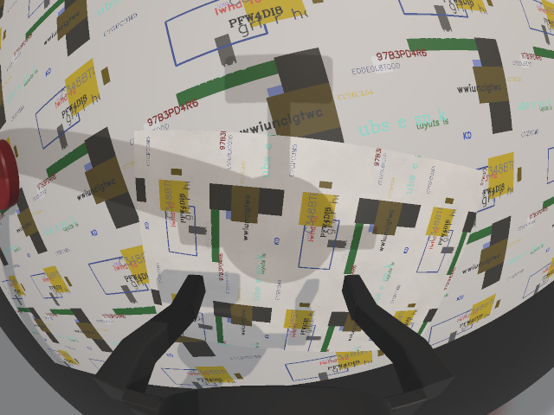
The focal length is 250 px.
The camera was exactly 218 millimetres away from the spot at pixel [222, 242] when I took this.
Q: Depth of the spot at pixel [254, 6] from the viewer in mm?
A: 151 millimetres
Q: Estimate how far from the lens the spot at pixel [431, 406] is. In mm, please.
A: 1698 millimetres
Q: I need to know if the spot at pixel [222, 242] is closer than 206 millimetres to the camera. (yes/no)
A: no
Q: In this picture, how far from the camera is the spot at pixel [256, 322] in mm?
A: 250 millimetres
